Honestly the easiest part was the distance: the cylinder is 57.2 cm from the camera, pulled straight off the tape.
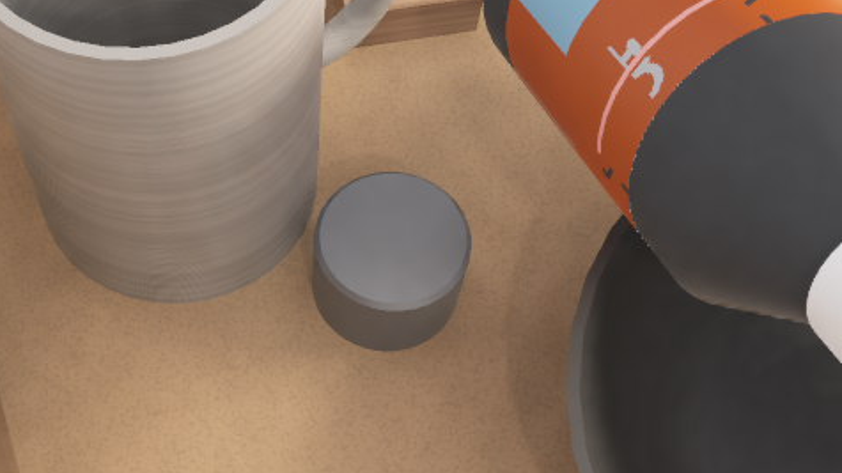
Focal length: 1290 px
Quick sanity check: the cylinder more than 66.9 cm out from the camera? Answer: No
